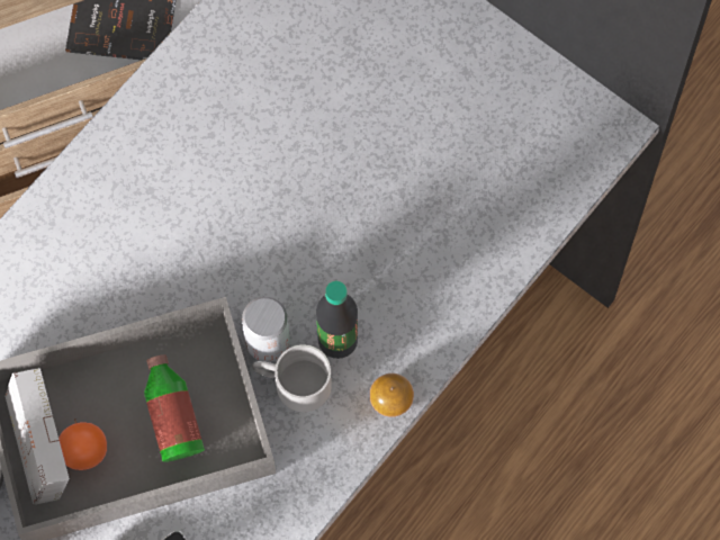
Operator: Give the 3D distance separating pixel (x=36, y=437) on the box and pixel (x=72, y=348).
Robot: 0.16 m
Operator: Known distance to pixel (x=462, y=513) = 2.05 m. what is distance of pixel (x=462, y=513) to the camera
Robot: 2.05 m
